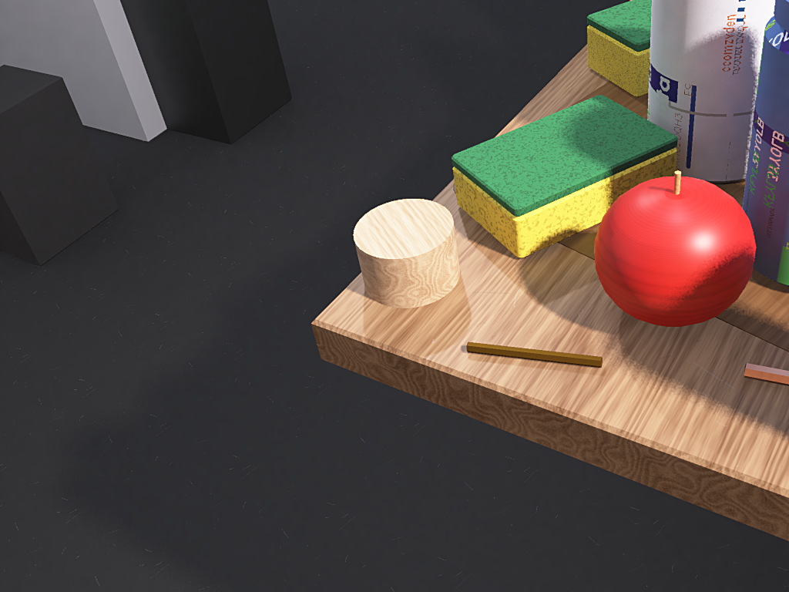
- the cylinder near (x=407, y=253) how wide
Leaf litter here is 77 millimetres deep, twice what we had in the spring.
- About 48 millimetres
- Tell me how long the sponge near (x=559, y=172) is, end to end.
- About 113 millimetres
